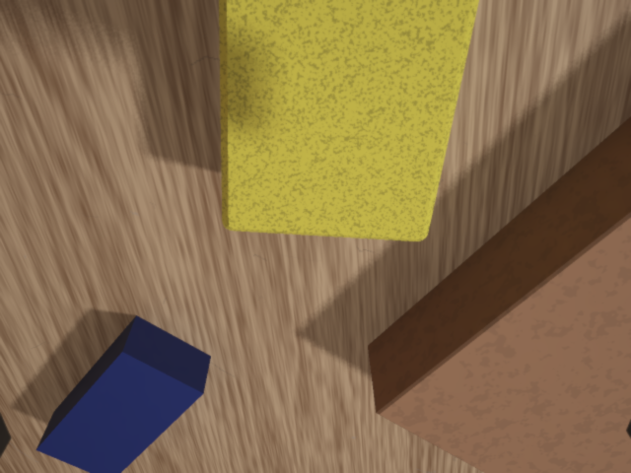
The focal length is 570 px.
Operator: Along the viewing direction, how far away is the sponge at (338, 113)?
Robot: 13.6 cm
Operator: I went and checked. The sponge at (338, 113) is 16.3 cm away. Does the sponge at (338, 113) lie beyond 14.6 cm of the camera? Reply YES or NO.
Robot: YES
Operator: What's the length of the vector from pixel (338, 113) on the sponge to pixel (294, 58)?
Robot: 2 cm
